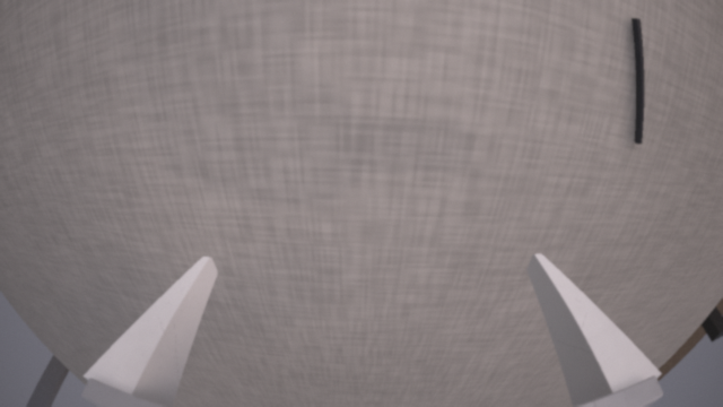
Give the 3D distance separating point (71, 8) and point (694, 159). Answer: 38.9 cm
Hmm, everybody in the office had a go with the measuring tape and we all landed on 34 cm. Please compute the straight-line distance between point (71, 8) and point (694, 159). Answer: 34 cm
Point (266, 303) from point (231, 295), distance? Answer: 2.2 cm
